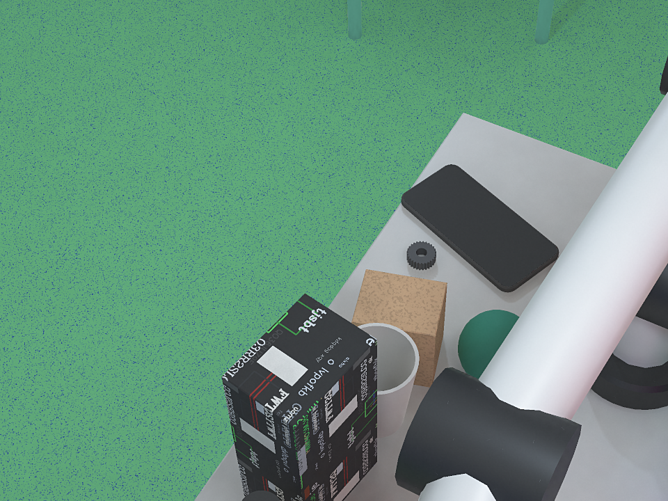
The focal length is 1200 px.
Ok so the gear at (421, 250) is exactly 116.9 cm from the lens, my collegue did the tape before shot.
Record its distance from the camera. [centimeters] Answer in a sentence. That's given as 116.9 cm.
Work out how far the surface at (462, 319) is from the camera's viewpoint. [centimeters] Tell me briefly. Depth: 112.4 cm.
